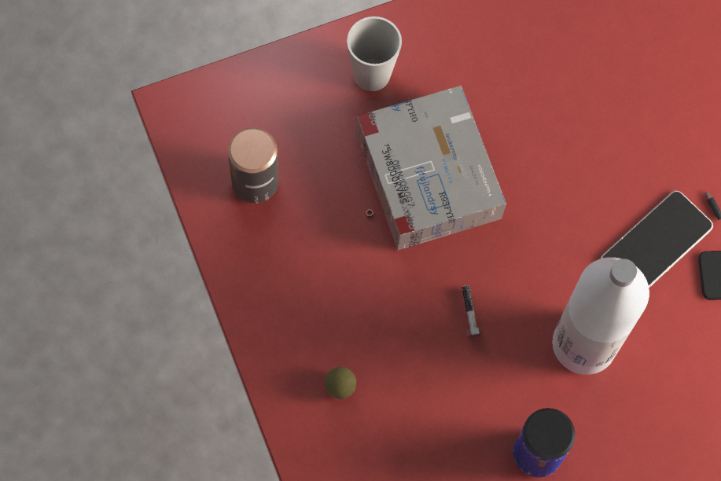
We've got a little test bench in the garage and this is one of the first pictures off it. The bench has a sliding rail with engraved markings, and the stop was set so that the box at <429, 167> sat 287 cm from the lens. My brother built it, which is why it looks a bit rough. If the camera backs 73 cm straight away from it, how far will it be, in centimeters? It works out to 360 cm.
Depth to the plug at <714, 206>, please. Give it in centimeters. Depth: 293 cm.
